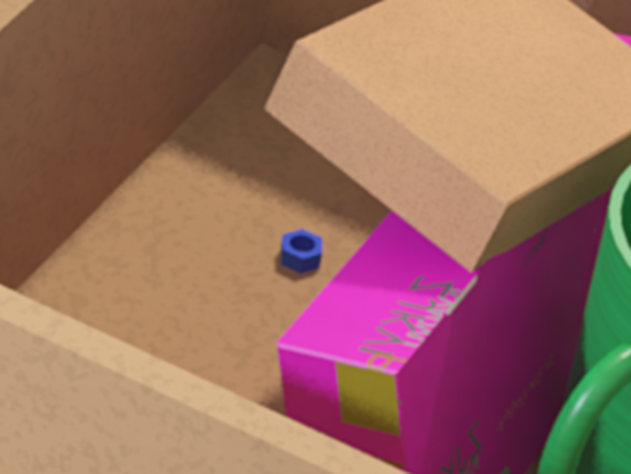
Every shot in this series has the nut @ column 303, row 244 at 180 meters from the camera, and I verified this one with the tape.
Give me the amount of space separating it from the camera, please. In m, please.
About 1.09 meters, going by the photo. Is 180 meters a typo?
